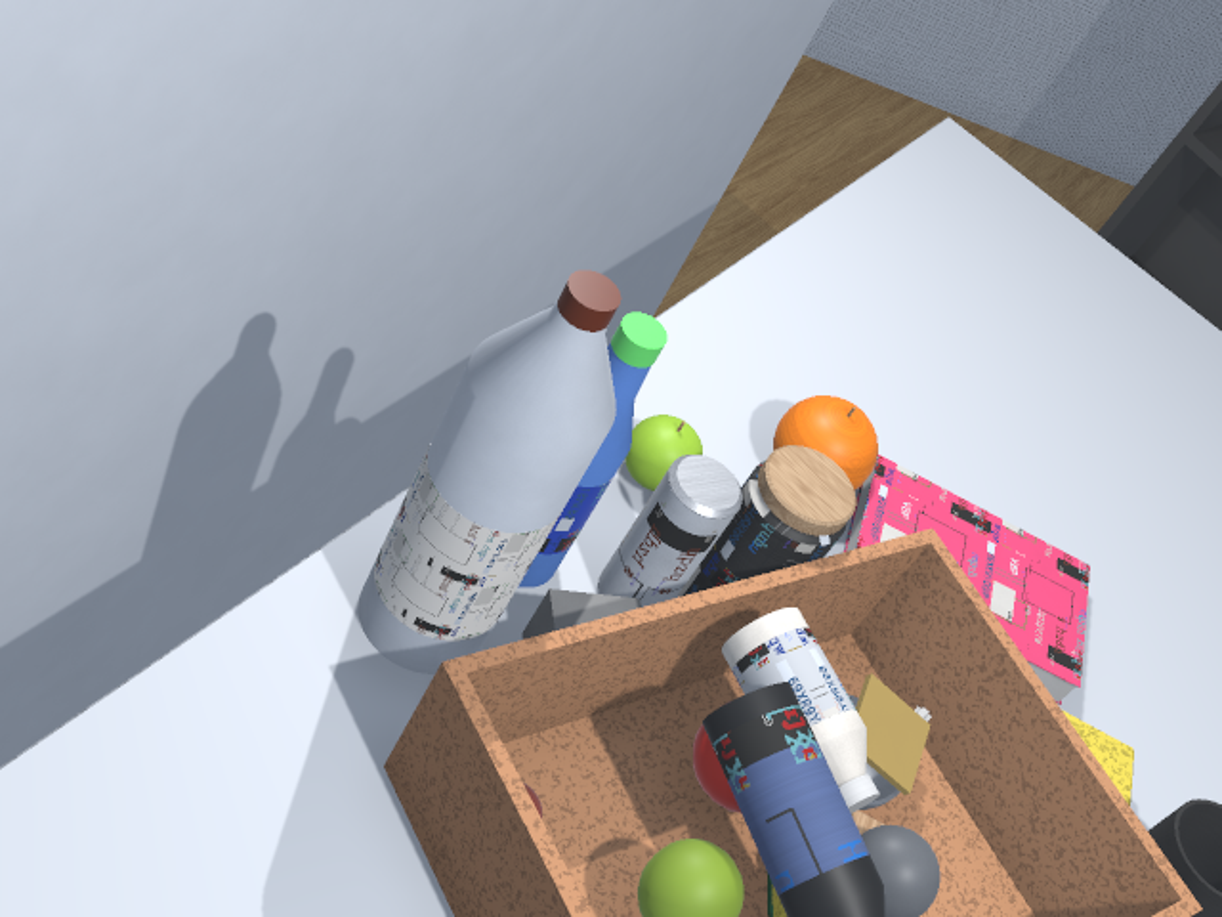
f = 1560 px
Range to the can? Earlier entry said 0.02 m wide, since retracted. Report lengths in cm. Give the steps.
Actual span ≈ 4.9 cm
Opposite edges: (640, 515), (703, 555)
Span in the image = √((703 − 640)² + (555 − 515)²) = 75 px
Distance from the camera = focal length × actual span / span in the image = 1560 × 4.9 / 75 = 101.9 cm
